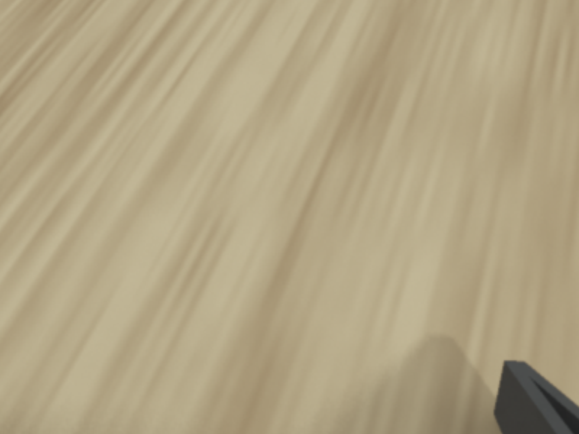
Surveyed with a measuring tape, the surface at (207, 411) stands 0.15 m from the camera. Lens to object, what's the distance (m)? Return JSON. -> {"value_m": 0.15}
